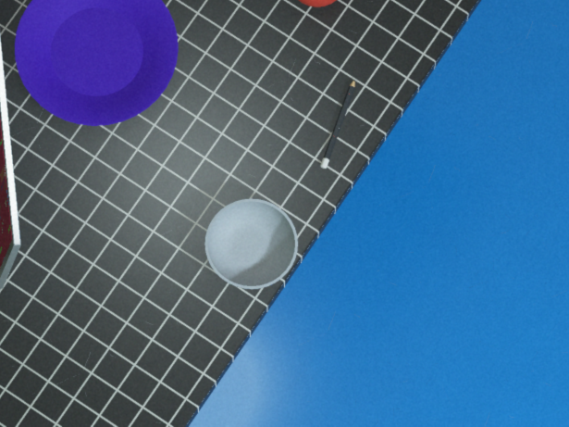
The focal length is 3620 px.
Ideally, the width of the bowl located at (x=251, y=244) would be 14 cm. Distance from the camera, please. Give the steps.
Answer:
Physical size ≈ 10.4 cm
Edges: (205, 244), (297, 244)
Apparent size = 297 - 205 = 92 px
Depth = focal length * physical size / apparent size = 3620 * 10.4 / 92 = 409.2 cm
